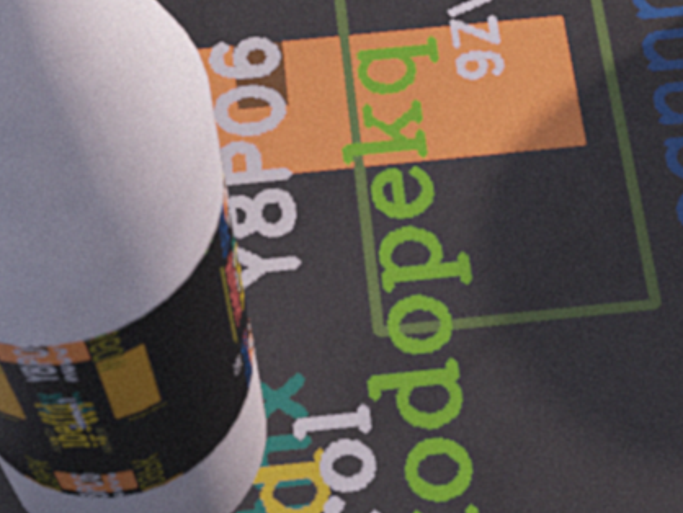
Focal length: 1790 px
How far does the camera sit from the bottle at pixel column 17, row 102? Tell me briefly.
It's roughly 25.6 cm from the lens.
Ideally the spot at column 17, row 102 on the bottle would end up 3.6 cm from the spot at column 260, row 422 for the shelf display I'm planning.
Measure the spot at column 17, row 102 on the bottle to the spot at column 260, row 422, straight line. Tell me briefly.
It comes to 15.9 cm.
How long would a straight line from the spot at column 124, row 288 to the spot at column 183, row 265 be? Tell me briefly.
Roughly 1.4 cm.
